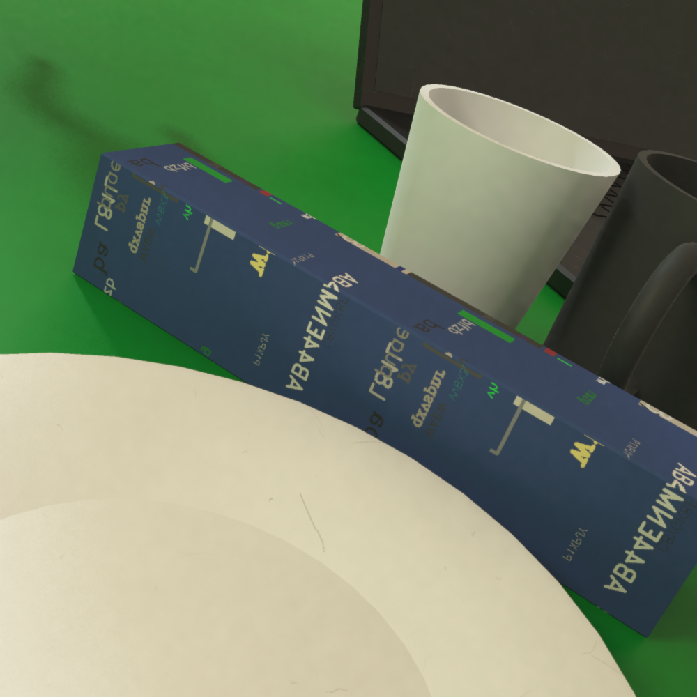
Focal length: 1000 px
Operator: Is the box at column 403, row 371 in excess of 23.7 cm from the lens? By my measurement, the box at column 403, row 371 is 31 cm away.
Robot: yes
